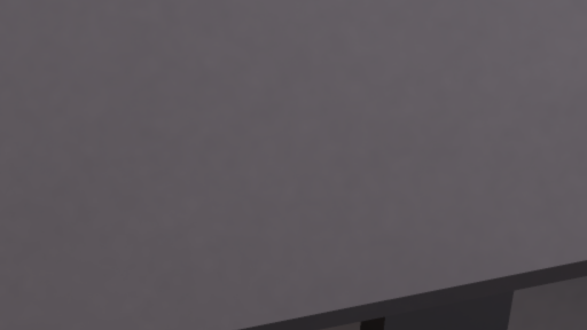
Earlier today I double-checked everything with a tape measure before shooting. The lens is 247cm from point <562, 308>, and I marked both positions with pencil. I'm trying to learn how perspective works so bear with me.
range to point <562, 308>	247cm.
